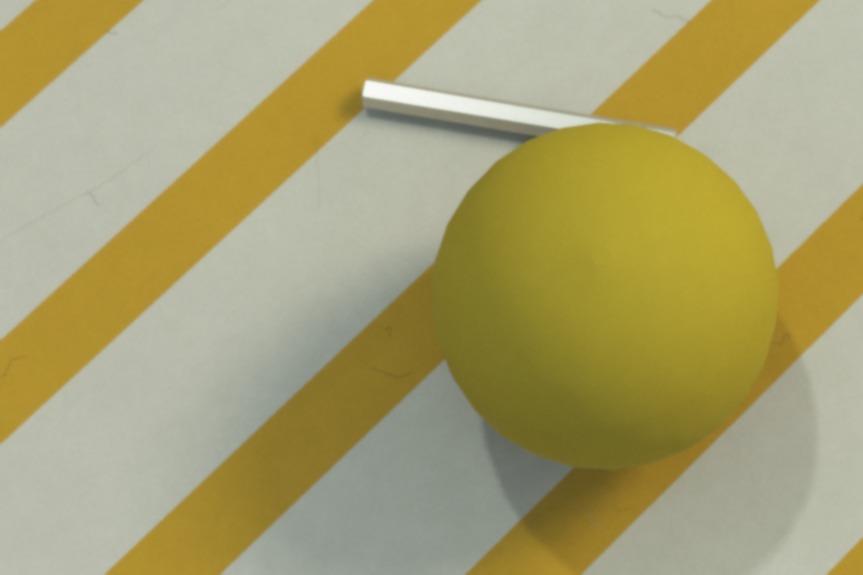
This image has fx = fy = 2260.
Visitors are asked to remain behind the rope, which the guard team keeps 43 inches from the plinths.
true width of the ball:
1.8 inches
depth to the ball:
11 inches
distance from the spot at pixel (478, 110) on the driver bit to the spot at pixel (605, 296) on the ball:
2.3 inches
